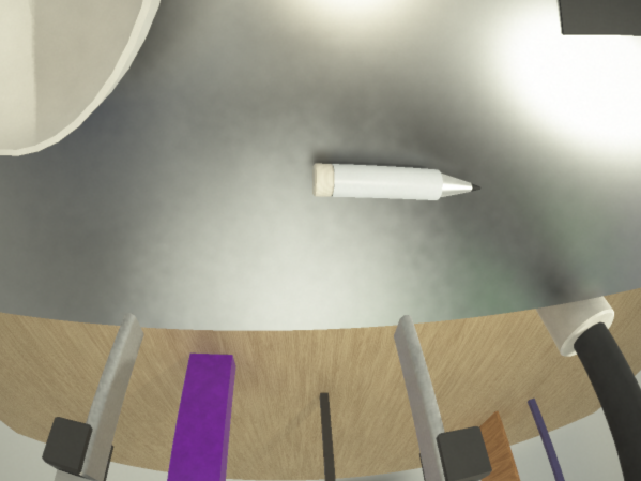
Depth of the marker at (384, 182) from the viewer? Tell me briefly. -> The scene depth at the marker at (384, 182) is 18.1 cm.
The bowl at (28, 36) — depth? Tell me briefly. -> The scene depth at the bowl at (28, 36) is 11.2 cm.
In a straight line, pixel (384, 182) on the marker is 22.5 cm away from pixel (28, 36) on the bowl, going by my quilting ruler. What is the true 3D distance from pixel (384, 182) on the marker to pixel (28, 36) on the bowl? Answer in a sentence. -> As the crow flies, pixel (384, 182) on the marker to pixel (28, 36) on the bowl is 22.5 cm.
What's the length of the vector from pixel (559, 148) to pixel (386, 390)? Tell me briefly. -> Between pixel (559, 148) and pixel (386, 390), the distance is 194 cm.
